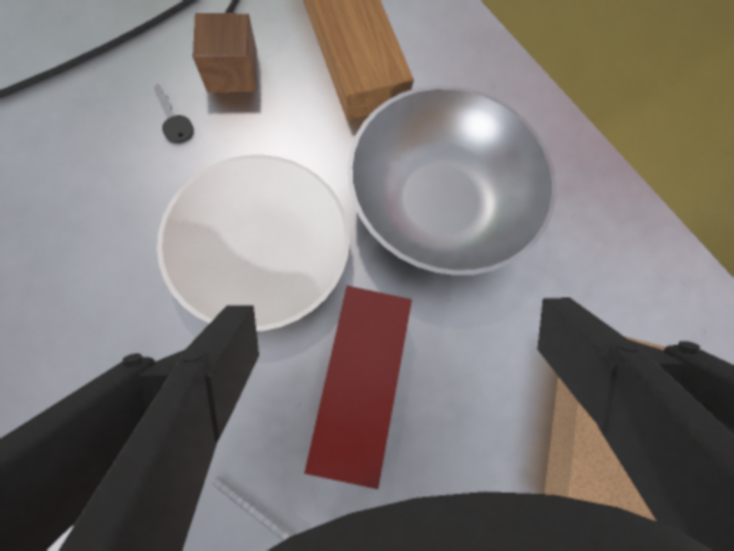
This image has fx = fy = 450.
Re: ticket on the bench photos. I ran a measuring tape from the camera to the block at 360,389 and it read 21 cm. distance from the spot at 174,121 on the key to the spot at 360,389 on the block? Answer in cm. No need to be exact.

20 cm

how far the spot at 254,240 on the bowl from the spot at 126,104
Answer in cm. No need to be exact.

I get 13 cm.

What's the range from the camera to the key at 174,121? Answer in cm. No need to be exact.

28 cm from the camera.

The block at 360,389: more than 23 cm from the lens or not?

Nope.

